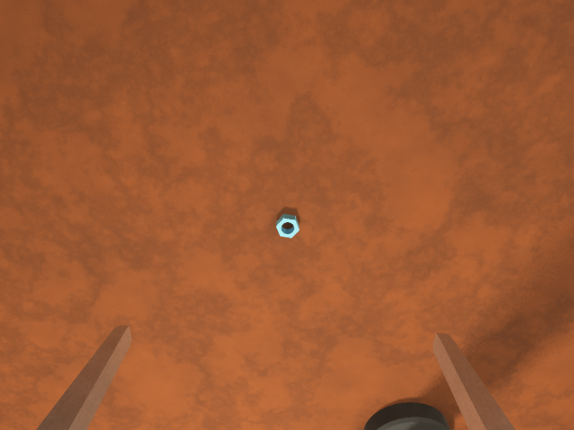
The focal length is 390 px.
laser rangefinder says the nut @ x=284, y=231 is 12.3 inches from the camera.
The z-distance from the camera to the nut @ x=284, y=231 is 12.3 inches.
